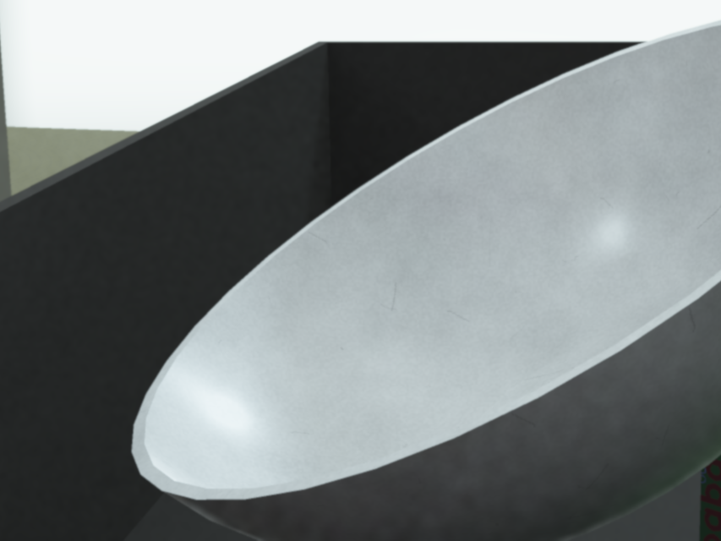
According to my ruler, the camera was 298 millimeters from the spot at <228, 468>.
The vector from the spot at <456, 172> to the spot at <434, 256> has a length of 18 millimeters.
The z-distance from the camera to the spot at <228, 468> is 298 millimeters.
